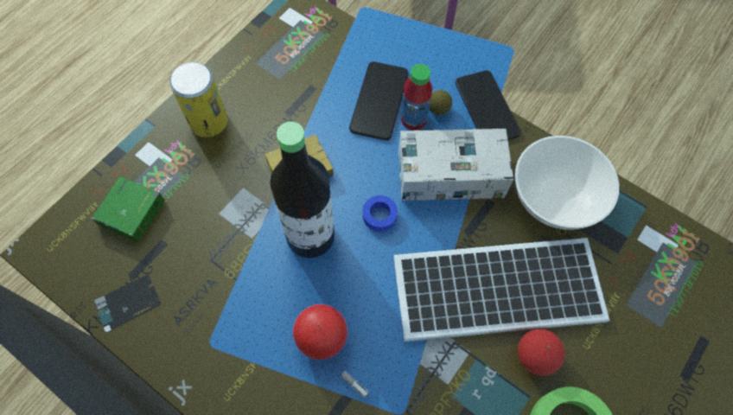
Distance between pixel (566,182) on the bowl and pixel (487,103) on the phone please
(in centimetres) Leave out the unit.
19.1

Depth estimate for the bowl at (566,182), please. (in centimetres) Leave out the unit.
98.7

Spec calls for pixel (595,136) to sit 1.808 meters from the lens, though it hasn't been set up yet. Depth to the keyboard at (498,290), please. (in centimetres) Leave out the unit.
89.6

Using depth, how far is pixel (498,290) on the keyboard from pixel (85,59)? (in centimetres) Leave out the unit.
171.7

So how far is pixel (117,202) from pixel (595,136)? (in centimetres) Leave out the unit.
150

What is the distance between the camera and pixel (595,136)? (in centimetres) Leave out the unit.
192.1

